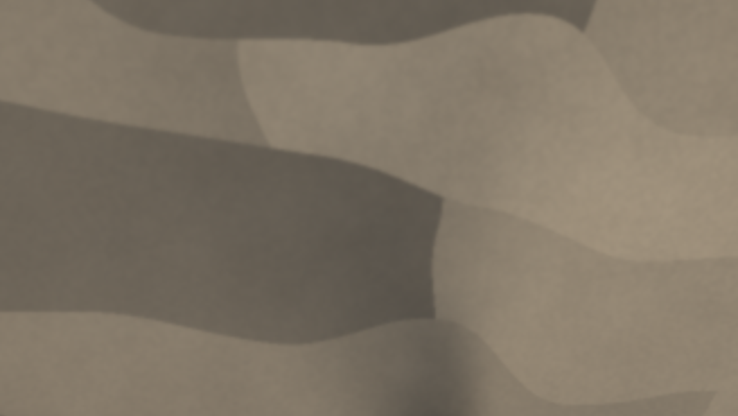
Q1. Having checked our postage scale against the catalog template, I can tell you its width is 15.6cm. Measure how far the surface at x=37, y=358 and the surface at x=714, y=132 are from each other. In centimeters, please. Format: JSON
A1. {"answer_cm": 7.8}

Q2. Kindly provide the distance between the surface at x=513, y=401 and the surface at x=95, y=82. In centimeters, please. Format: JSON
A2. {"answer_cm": 6.3}

